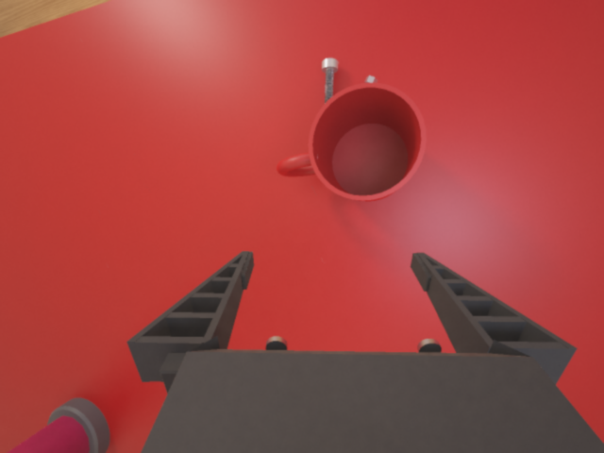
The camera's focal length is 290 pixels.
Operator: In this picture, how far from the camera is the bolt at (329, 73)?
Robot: ~268 millimeters
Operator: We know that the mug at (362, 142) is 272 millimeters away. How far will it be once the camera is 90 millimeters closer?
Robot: 182 millimeters
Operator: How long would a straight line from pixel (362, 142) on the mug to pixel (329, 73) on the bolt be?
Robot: ~72 millimeters
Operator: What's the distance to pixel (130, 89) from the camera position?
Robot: ~339 millimeters
